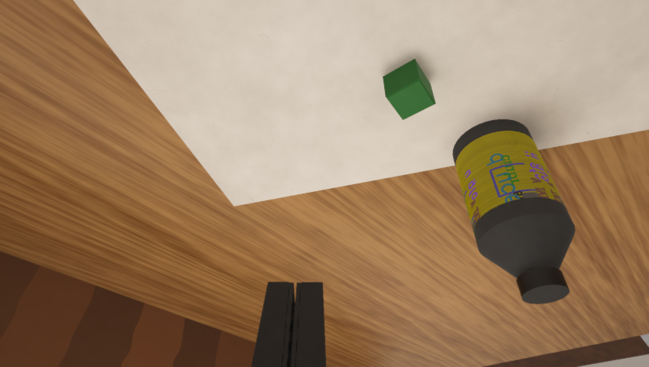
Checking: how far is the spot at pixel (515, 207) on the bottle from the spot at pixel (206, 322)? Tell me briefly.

Estimated: 22.8 in.

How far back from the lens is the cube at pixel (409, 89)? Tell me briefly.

Depth: 11.2 in.

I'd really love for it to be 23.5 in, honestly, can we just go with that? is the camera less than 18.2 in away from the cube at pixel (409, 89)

Yes.

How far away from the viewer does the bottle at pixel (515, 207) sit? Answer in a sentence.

Its depth is about 11.1 in.

